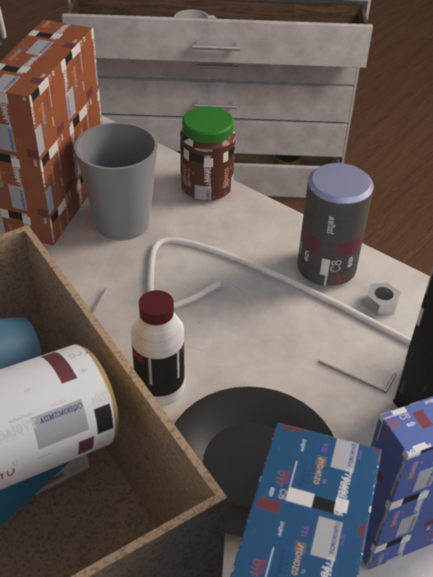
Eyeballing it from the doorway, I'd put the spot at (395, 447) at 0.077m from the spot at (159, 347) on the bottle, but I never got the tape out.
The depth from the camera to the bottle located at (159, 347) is 0.669m.
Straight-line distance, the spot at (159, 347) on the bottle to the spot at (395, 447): 0.234m.
